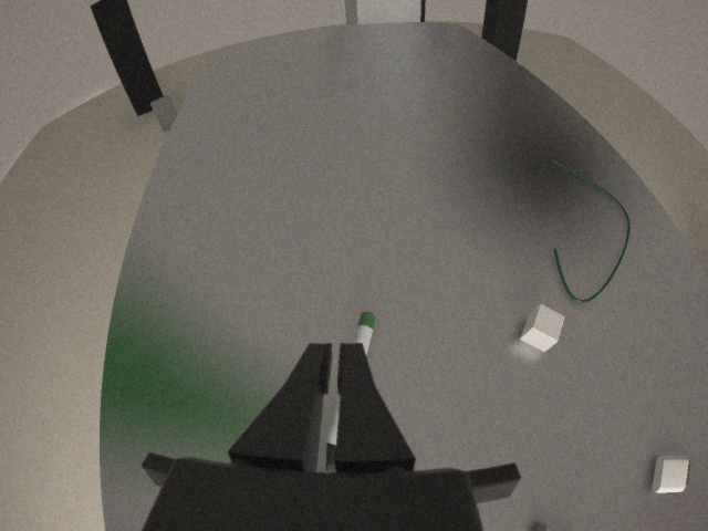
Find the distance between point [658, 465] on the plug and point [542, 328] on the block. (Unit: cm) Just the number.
18.3
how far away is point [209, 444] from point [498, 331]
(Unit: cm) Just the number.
24.3
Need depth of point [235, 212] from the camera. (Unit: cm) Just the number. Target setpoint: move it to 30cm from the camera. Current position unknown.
32.7
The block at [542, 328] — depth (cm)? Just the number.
21.2
